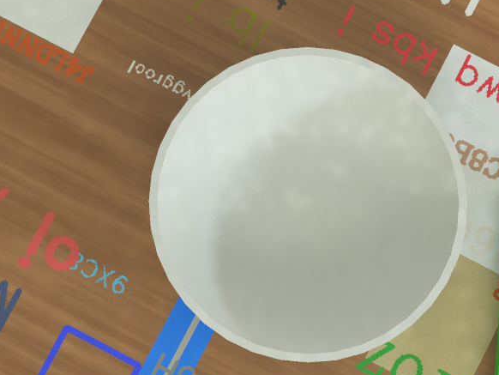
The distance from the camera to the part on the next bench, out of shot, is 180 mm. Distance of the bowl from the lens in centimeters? Approx. 75.4 cm.
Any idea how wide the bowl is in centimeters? Approx. 11.5 cm.
